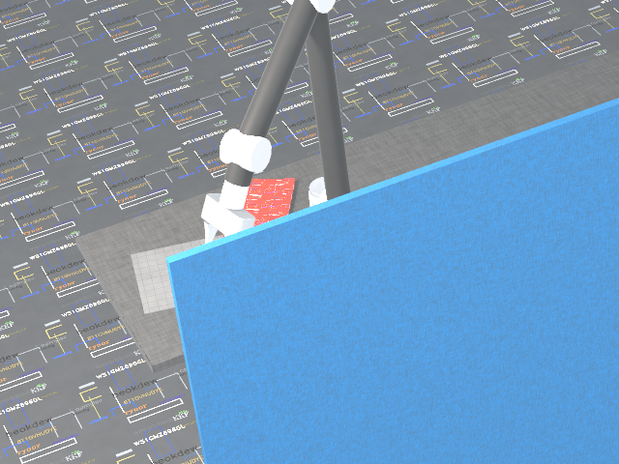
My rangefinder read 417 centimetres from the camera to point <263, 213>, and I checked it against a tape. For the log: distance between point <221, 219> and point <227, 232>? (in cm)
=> 3 centimetres
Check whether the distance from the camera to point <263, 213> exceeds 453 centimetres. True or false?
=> false
